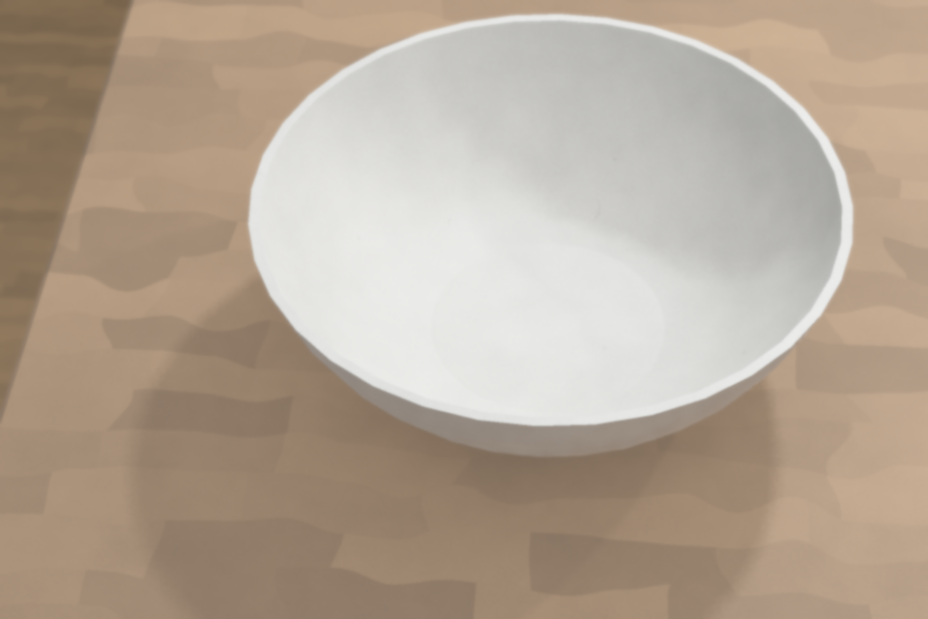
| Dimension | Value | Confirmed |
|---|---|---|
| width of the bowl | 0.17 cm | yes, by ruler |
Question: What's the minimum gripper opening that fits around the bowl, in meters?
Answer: It looks closer to 0.174 metres, so I'd double-check that 0.17 cm.

